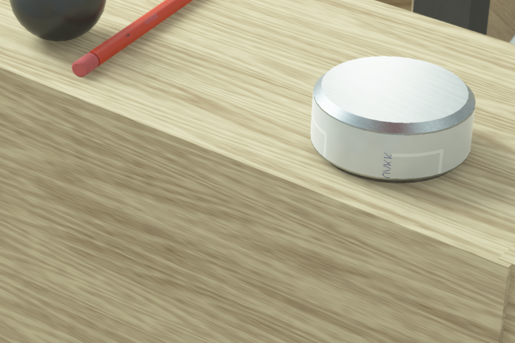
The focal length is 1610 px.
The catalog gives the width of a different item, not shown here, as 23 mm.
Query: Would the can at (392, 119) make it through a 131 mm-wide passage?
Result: Yep.
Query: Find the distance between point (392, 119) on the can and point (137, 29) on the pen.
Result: 210 mm.
